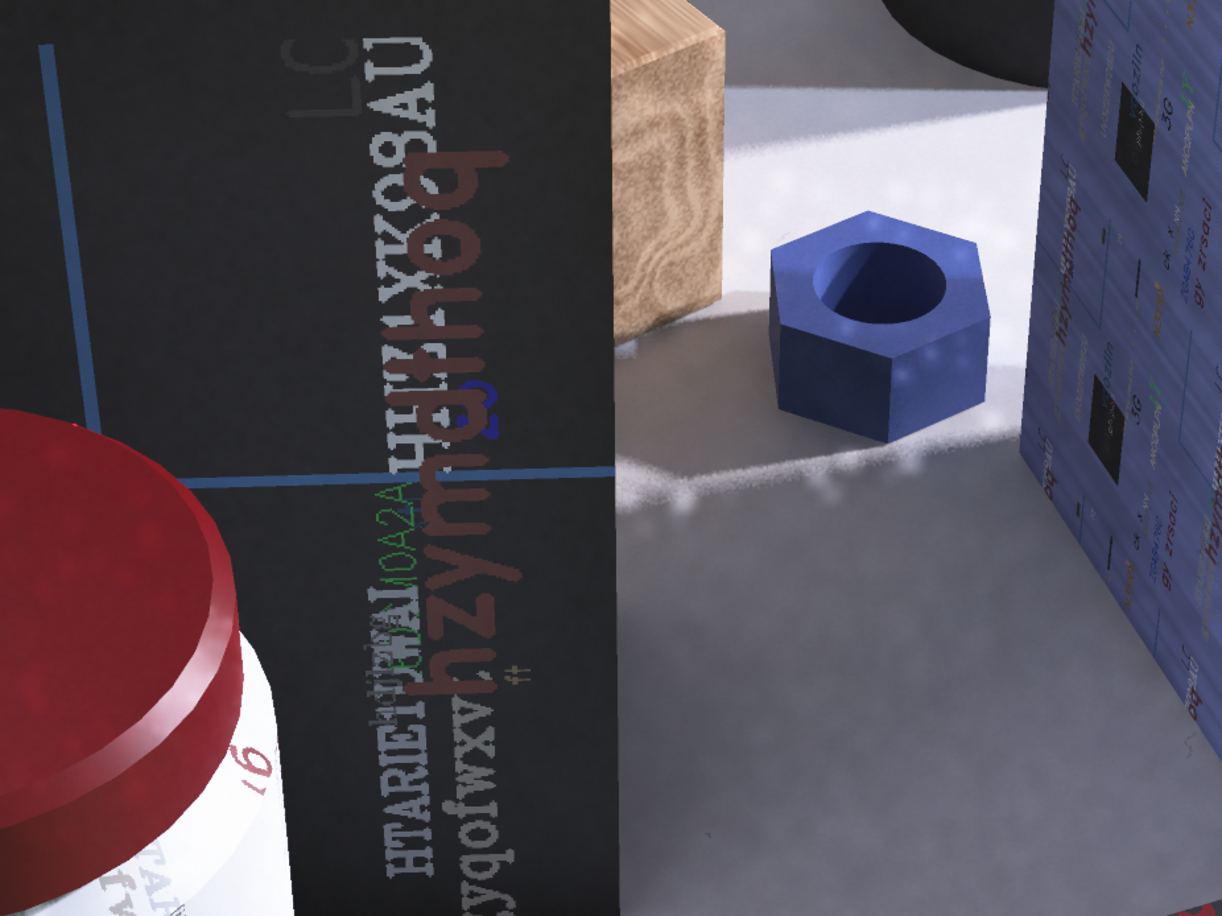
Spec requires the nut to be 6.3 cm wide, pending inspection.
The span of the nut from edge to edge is 3.3 cm.
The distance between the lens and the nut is 59.4 cm.
